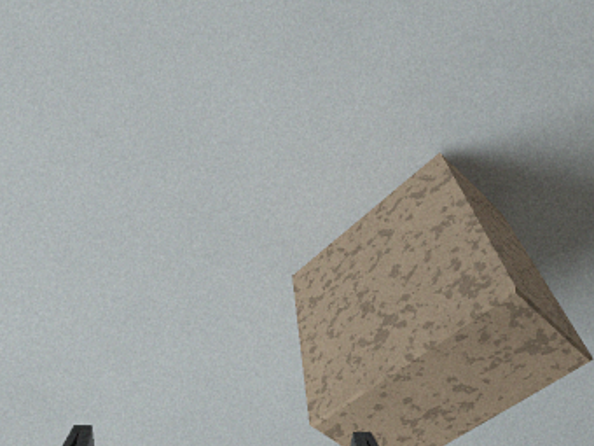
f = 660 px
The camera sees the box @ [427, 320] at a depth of 165 mm.
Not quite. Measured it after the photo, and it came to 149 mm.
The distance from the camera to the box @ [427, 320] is 149 mm.
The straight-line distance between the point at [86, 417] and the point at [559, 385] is 172 mm.
